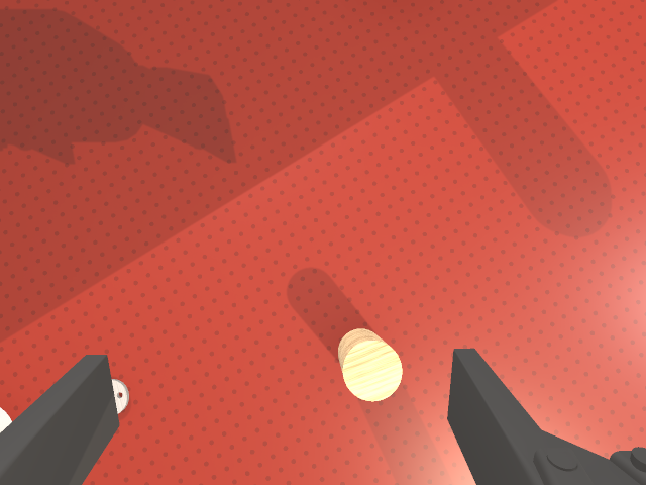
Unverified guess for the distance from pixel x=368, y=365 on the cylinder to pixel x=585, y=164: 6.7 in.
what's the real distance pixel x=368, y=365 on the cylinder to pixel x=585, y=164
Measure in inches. Approximately 8.7 in.
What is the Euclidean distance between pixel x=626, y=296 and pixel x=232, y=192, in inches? Approximately 11.4 in.
